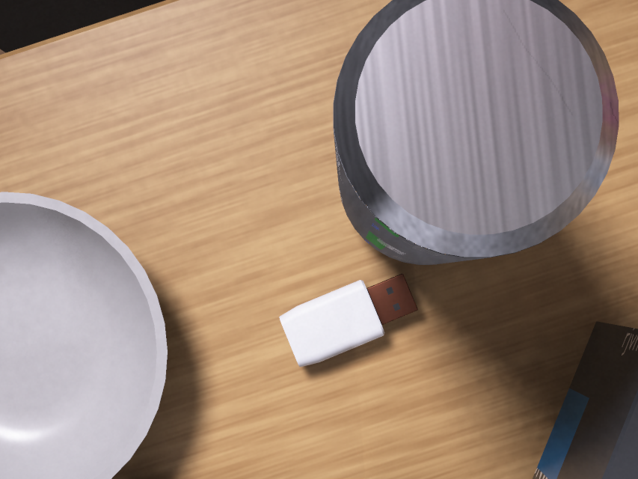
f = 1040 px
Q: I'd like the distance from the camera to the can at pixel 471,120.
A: Around 7.4 inches.
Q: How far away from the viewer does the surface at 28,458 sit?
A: Close to 12.3 inches.
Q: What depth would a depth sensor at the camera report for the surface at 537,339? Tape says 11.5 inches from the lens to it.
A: The depth is 11.5 inches.
